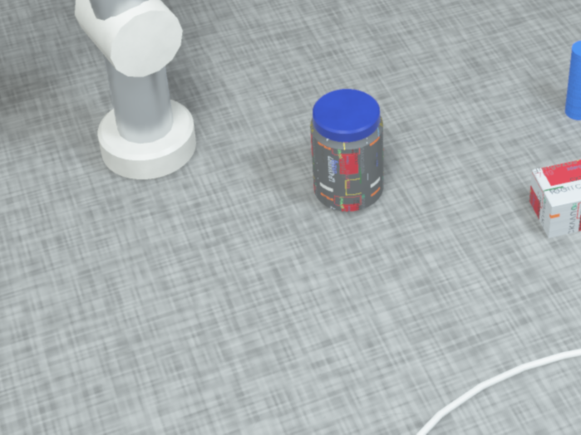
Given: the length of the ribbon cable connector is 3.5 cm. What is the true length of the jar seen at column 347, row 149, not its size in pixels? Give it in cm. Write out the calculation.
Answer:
Depth: about 129.1 cm
Endpoints: (345, 89), (347, 211)
Size in the image = sqrt((347 - 345)^2 + (211 - 89)^2) = 122 px
Focal length: about 1300 px
Physical size = depth * size in the image / focal length = 129.1 * 122 / 1300 = 12.1 cm
